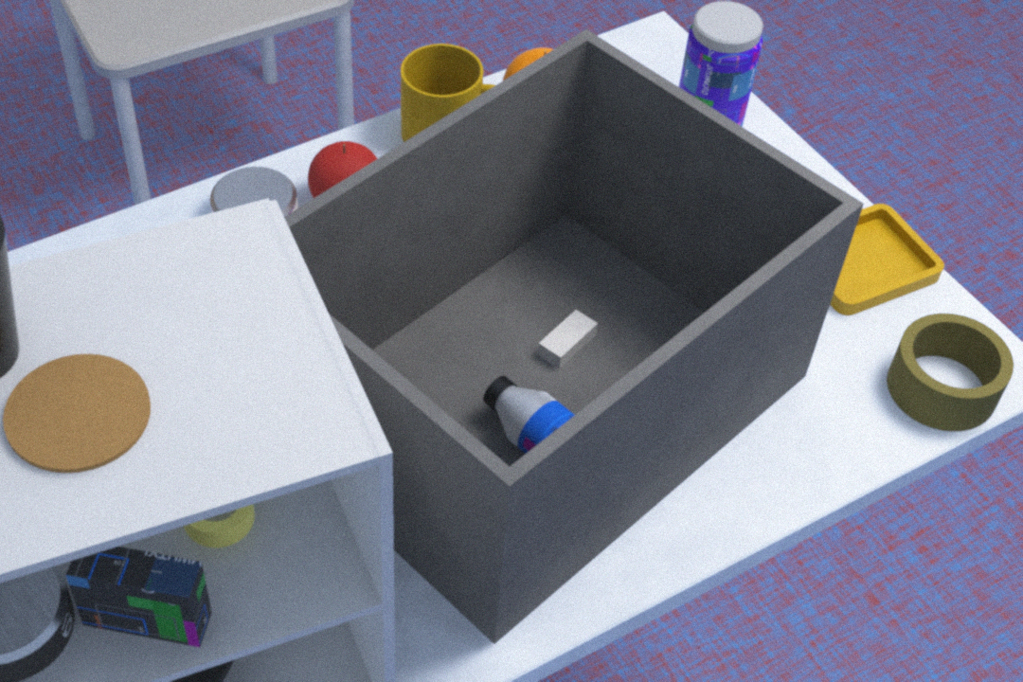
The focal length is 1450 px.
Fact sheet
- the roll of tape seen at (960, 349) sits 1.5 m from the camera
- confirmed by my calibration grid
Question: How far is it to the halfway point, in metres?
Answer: 0.75 m

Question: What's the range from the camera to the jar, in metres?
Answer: 1.63 m

